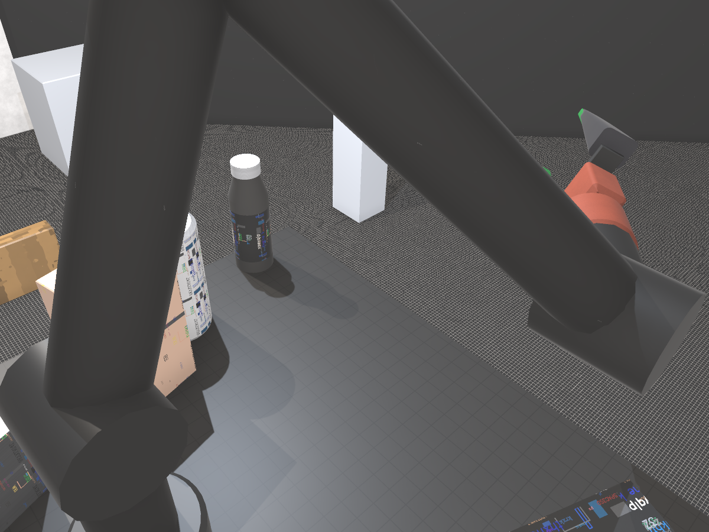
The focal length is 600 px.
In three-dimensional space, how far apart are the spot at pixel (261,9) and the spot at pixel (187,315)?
About 372 mm.
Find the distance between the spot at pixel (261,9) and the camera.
About 235 mm.
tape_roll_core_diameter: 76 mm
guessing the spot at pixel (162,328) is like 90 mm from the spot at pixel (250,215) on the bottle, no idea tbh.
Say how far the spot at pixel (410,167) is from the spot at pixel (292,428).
About 300 mm.
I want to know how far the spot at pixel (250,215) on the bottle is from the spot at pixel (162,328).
About 326 mm.
